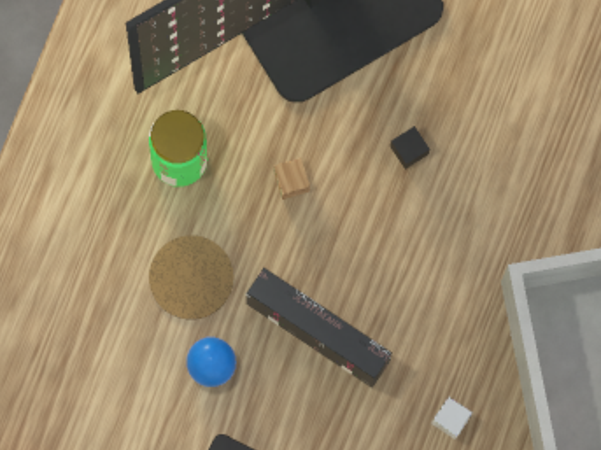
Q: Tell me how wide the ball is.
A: about 0.05 meters
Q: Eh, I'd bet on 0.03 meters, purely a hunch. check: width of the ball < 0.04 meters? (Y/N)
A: N
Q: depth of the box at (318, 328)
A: about 4.26 meters
